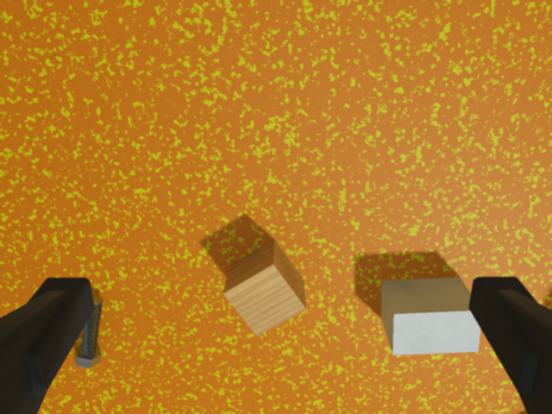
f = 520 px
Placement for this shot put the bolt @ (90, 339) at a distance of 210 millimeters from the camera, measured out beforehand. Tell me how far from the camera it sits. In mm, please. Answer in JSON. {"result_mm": 210}
